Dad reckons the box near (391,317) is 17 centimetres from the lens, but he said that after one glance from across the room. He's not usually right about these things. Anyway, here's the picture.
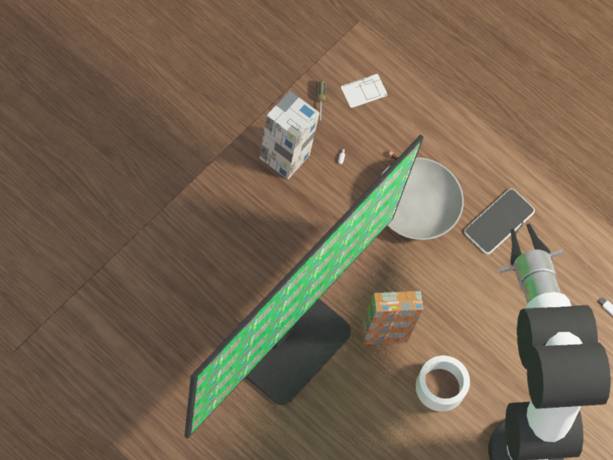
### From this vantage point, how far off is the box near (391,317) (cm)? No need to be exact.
Roughly 307 centimetres from the viewpoint.

